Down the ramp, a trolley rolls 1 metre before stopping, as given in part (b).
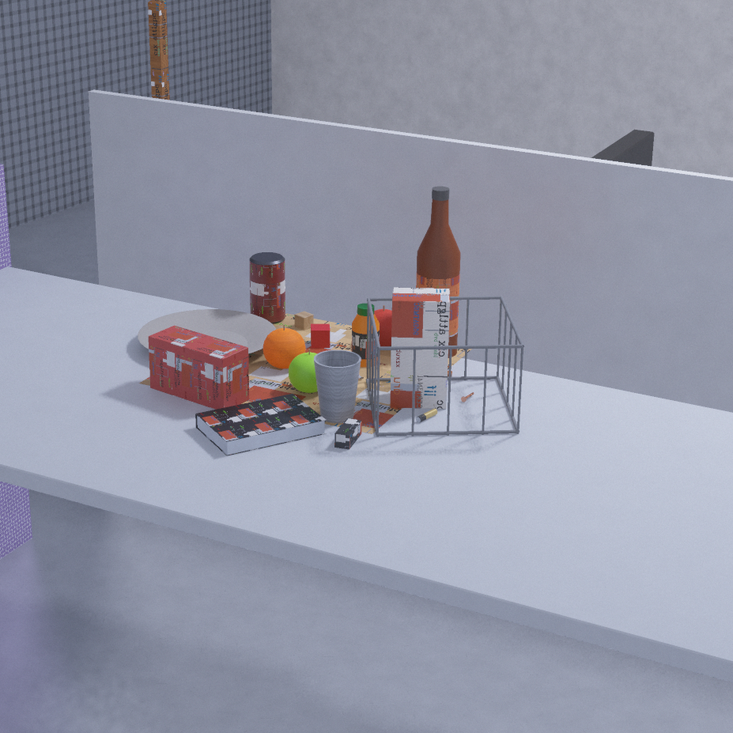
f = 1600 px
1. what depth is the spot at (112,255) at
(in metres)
3.5 metres
